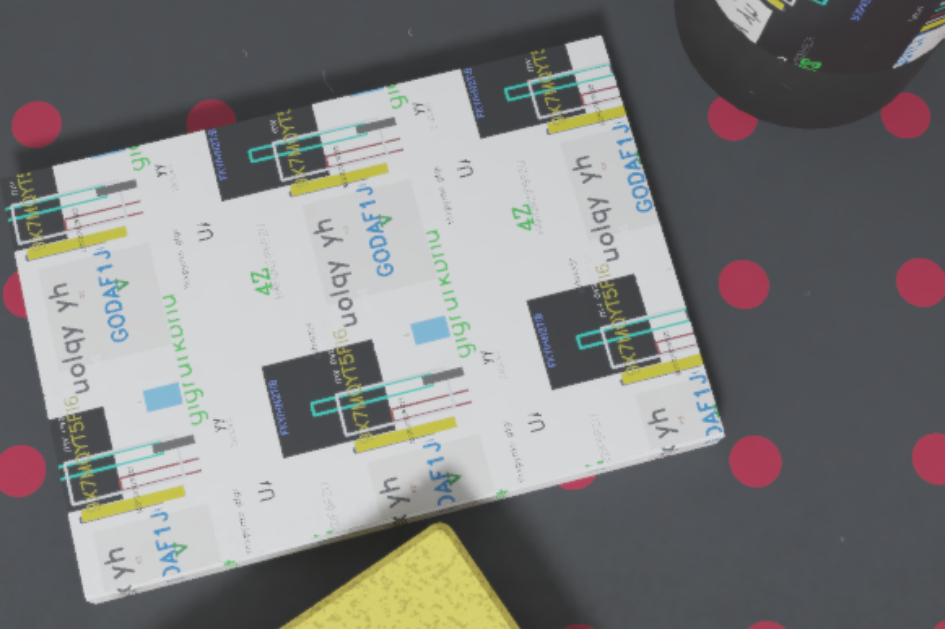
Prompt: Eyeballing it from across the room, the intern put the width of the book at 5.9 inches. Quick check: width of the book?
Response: The book: about 4.7 inches.

